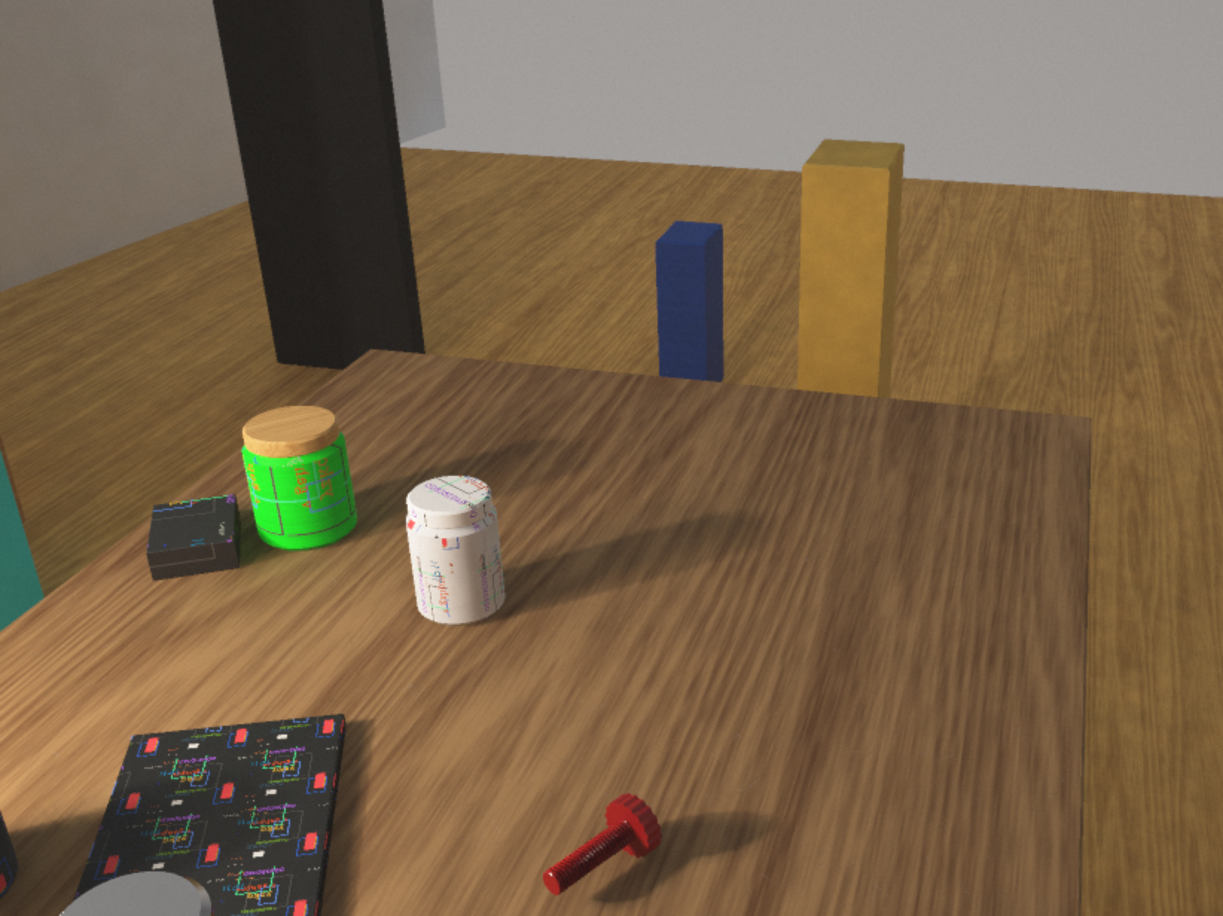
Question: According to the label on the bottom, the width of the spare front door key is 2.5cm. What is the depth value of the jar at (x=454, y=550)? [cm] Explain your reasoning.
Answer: Real size ≈ 6.6 cm
Endpoints: (411, 556), (498, 545)
Size in pixels = √((498 - 411)² + (556 - 545)²) = 88 px
Focal length ≈ 1330 px
Depth = focal length · real size / size in pixels = 1330 · 6.6 / 88 = 99.8 cm
